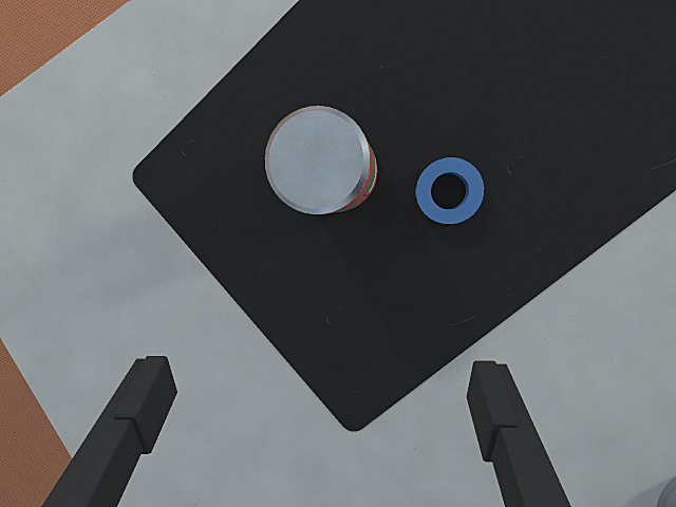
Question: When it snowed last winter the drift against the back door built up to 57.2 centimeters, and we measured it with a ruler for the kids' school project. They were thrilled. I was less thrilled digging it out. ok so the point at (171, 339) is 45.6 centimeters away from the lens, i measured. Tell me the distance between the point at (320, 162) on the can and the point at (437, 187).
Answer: 14.1 centimeters

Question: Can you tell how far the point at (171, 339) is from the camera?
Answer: 45.6 centimeters

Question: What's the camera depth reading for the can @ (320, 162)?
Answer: 30.4 centimeters

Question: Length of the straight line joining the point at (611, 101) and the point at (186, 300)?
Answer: 42.8 centimeters

